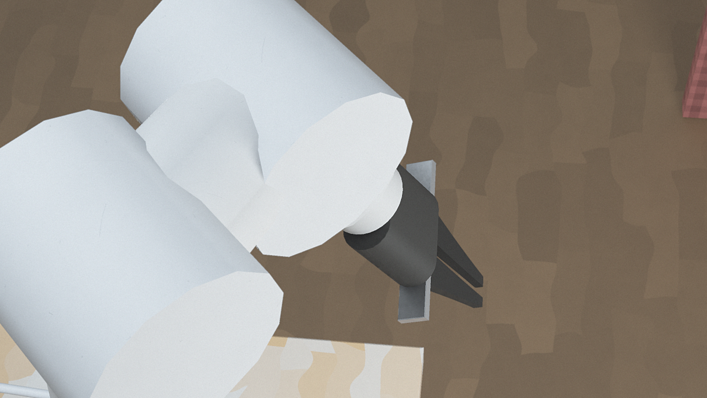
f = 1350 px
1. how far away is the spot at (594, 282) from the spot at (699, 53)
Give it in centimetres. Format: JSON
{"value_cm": 40.4}
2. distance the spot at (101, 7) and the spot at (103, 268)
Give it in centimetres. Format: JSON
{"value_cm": 204}
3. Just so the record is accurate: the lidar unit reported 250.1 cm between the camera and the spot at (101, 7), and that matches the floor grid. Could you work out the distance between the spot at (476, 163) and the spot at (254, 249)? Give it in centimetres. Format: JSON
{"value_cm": 40}
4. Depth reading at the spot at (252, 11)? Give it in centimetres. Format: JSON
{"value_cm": 64.4}
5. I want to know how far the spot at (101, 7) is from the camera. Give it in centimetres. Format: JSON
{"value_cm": 250.1}
